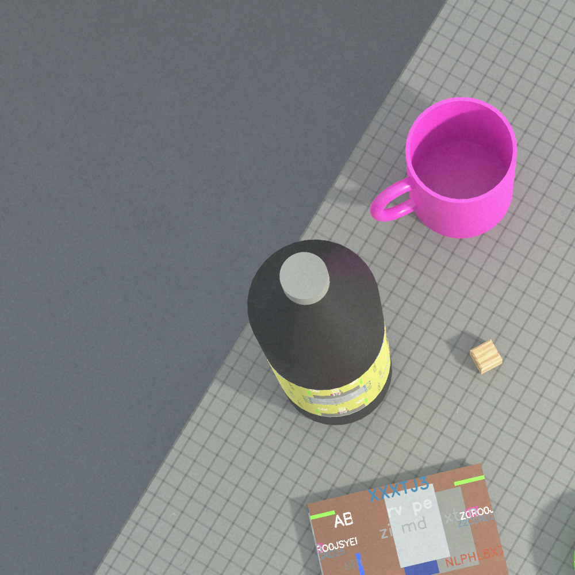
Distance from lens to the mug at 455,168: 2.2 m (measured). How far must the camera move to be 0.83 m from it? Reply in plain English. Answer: That comes to 1.37 m.
